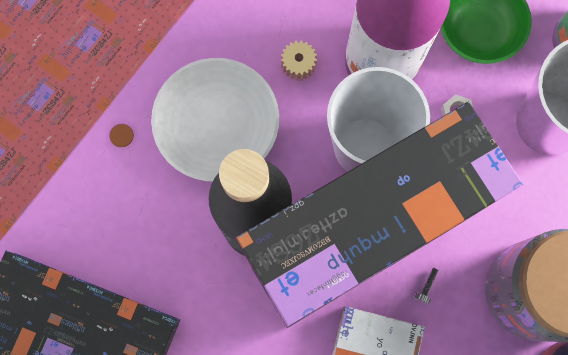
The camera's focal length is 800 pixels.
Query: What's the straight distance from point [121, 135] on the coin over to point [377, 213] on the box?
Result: 32 cm
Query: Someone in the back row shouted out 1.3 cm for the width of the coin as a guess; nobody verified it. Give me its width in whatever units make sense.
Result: 2.1 cm
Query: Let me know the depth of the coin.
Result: 72.1 cm
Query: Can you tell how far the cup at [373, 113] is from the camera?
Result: 70.7 cm
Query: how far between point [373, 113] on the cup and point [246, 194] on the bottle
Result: 25.9 cm
